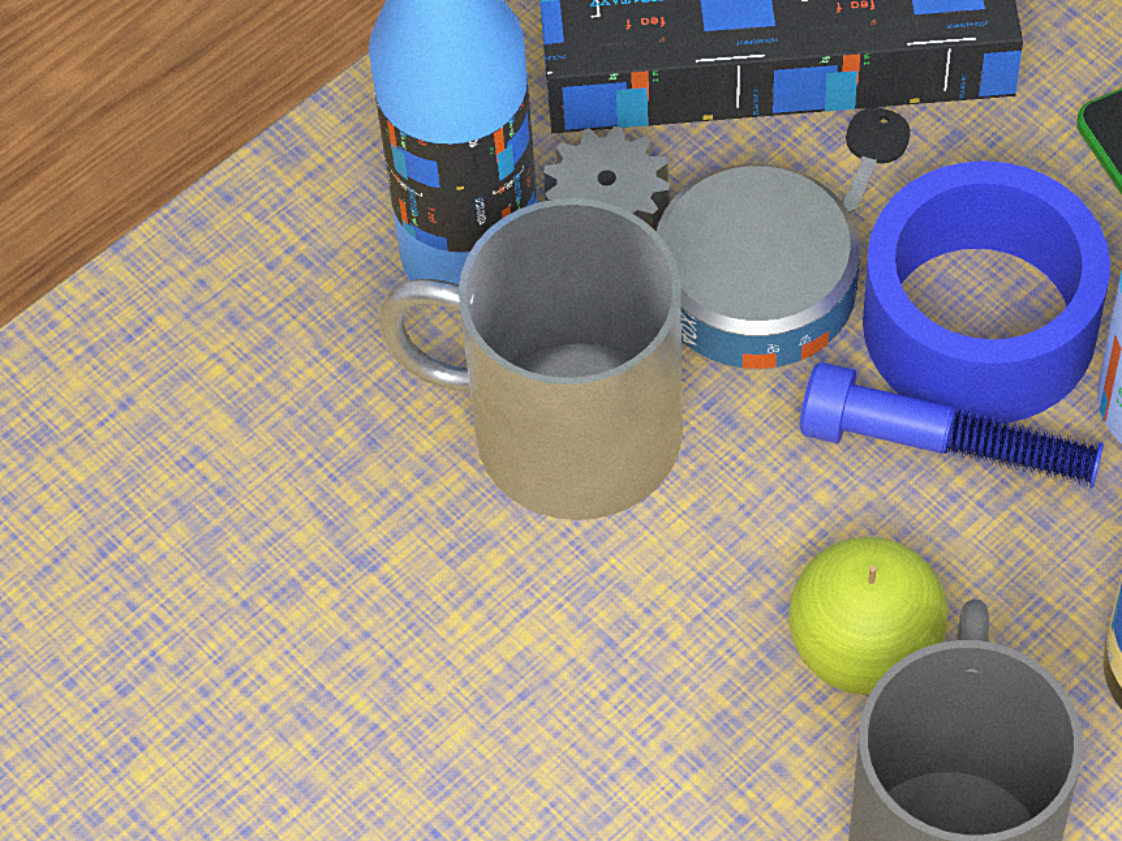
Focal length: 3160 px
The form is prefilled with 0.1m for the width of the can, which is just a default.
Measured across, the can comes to 0.08m.
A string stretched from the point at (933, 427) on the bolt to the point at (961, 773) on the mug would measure 0.15m.
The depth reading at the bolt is 1.27m.
